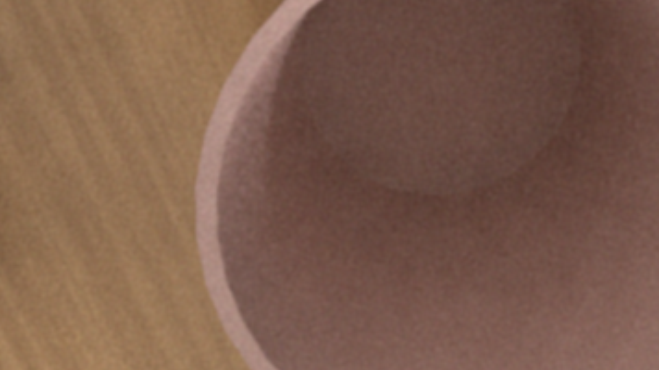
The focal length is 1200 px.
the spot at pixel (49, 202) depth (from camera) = 10 inches
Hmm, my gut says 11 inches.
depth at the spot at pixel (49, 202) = 10 inches
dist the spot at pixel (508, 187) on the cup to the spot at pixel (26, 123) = 4 inches
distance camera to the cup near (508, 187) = 9.8 inches
